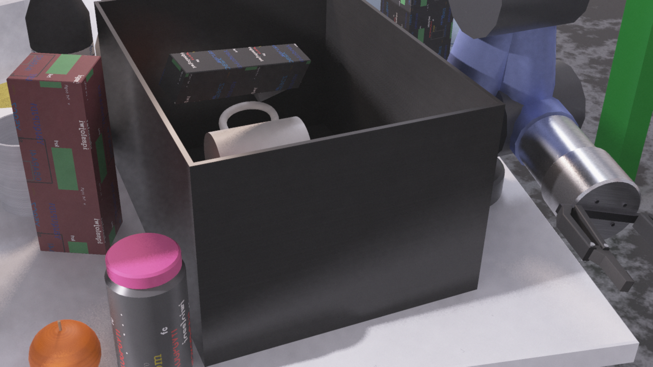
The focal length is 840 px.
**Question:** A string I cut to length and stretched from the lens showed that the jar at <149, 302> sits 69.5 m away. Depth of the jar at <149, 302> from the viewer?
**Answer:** That 69.5 m doesn't fit this picture. I'd estimate 69.5 centimeters.

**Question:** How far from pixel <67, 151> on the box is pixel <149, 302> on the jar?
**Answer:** about 23.9 centimeters

